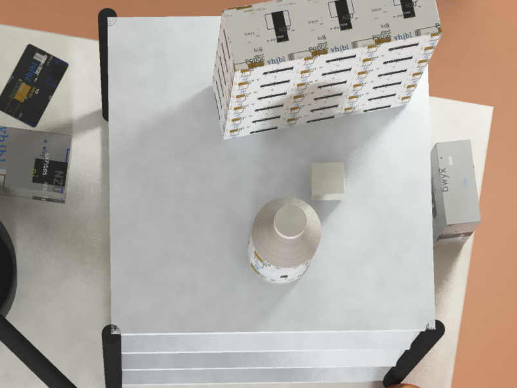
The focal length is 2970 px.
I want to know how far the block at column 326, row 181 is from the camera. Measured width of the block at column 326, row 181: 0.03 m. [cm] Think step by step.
Real span ≈ 3.0 cm (your figure)
Opposite edges: (309, 181), (344, 180)
Span in the image = √((344 − 309)² + (181 − 180)²) = 35 px
Depth = focal length × real span ÷ span in the image = 2970 × 3.0 ÷ 35 = 254.6 cm
